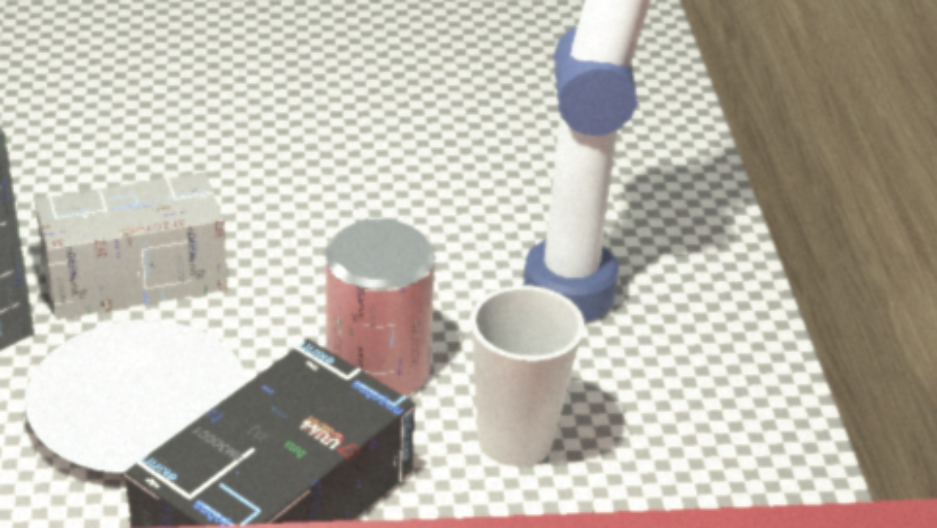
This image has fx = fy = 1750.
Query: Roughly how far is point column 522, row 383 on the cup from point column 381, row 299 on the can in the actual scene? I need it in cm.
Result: 11.1 cm
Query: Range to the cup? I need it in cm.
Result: 109.9 cm
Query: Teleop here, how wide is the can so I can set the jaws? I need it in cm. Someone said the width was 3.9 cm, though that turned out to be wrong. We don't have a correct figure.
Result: 7.3 cm
